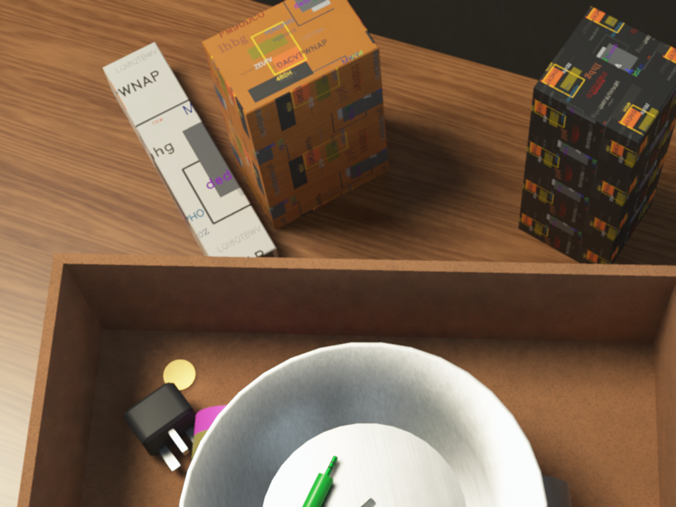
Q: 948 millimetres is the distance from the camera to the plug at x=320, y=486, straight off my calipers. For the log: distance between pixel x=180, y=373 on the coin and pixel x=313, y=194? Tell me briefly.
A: Pixel x=180, y=373 on the coin and pixel x=313, y=194 are 173 millimetres apart.
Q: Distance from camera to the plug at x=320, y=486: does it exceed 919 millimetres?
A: yep
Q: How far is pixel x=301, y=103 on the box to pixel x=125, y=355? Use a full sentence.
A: The straight-line distance between pixel x=301, y=103 on the box and pixel x=125, y=355 is 251 millimetres.
